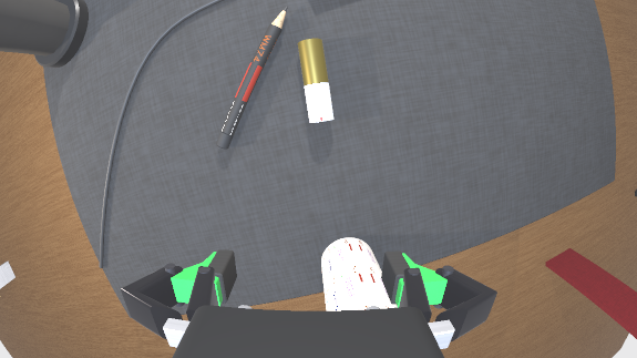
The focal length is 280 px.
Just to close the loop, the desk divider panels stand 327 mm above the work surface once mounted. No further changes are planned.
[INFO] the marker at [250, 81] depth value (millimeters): 222
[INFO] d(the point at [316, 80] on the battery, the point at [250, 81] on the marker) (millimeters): 55
